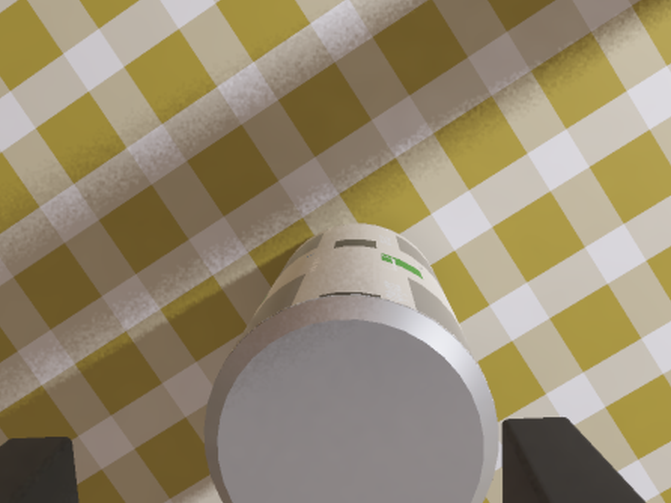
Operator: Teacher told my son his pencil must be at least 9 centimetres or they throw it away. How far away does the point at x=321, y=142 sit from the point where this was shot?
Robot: 24.9 centimetres
